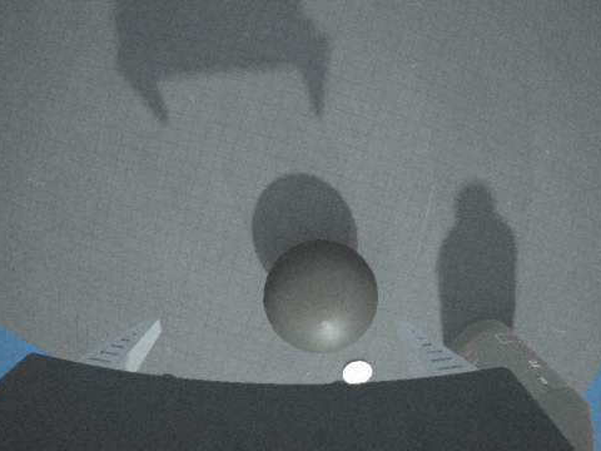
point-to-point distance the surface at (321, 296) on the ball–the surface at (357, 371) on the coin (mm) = 116
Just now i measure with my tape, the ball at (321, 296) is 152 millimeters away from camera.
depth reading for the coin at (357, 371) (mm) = 226
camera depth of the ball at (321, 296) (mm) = 152
